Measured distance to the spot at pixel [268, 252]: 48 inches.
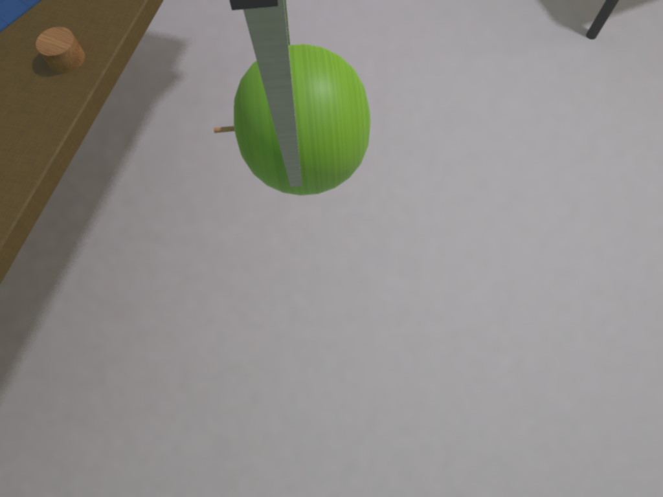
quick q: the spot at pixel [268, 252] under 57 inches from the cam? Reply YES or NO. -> YES
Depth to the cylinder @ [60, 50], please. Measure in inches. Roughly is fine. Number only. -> 23
